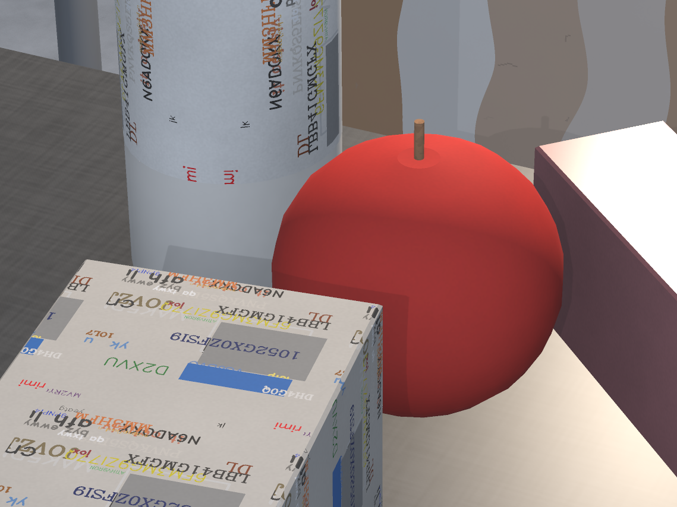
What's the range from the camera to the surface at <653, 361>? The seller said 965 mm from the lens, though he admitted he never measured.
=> 581 mm
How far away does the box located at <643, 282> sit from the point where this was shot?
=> 578 mm
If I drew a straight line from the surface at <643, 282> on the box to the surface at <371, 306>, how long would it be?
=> 89 mm
